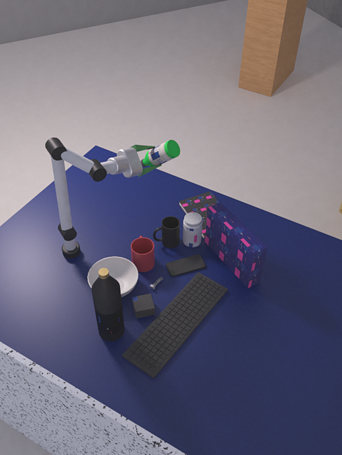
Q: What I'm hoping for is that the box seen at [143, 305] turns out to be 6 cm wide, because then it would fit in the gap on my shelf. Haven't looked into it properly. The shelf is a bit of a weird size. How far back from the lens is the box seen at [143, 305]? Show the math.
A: True span ≈ 6.9 cm
Edges: (133, 308), (153, 303)
Span in the image = √((153 − 133)² + (308 − 303)²) = 21 px
Focal length ≈ 500 px
Depth = focal length × true span ÷ span in the image = 500 × 6.9 ÷ 21 = 164.3 cm
